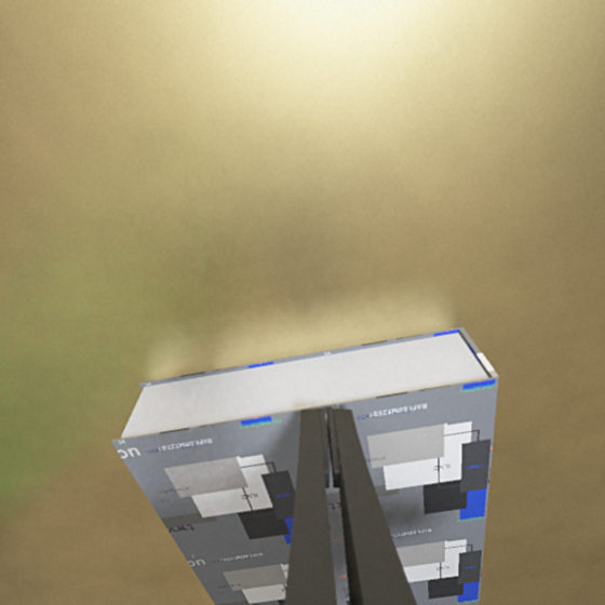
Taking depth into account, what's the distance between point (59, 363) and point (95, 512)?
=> approx. 10.9 cm
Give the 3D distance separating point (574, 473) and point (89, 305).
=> approx. 26.8 cm
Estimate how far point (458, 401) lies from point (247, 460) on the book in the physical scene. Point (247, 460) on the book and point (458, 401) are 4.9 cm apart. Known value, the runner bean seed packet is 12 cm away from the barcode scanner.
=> 4.9 cm
